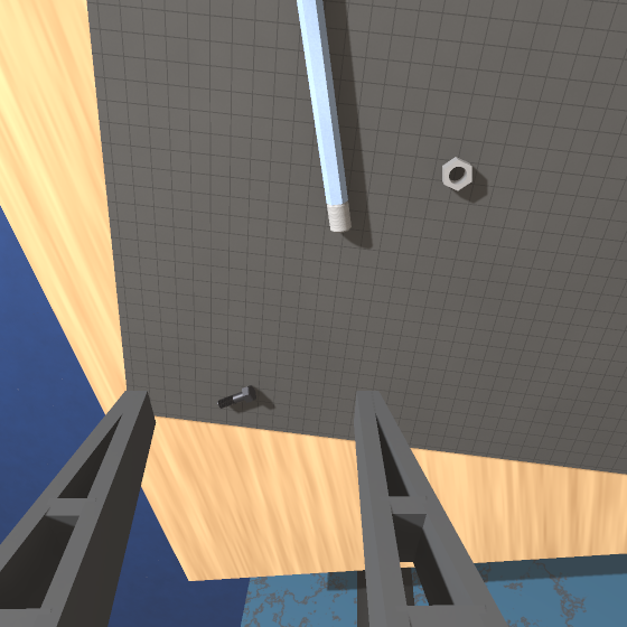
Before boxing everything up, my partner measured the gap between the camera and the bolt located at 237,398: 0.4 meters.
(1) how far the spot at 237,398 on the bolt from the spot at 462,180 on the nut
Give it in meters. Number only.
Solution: 0.224
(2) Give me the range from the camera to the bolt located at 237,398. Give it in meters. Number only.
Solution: 0.4
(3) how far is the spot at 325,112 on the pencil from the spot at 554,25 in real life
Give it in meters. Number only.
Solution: 0.128
